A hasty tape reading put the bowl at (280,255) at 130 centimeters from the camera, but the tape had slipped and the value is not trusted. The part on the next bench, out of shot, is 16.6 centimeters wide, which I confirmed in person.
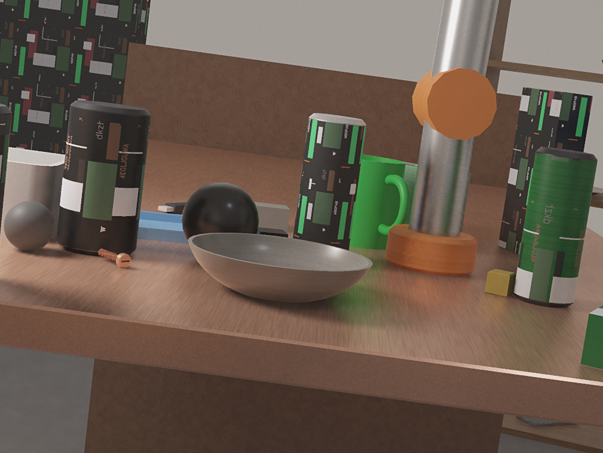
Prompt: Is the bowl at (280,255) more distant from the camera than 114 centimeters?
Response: nope

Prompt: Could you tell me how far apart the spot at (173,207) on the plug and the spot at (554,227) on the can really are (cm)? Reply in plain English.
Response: About 44 centimeters apart.

